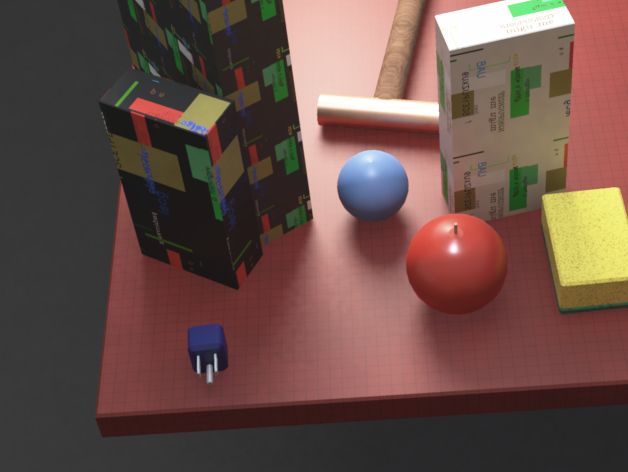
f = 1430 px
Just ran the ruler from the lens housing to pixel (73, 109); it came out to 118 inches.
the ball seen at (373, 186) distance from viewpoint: 50 inches
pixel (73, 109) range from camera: 118 inches
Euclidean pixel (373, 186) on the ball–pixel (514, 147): 5 inches
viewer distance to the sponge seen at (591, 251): 48 inches
